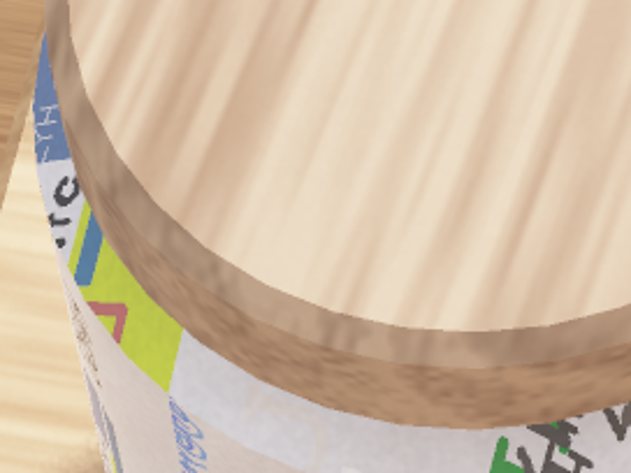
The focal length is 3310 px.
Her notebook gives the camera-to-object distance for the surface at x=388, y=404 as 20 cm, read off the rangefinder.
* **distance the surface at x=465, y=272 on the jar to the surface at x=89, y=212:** 3 cm.
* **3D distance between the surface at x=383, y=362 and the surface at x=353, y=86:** 2 cm.
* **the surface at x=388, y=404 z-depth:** 20 cm.
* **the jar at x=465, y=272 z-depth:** 20 cm.
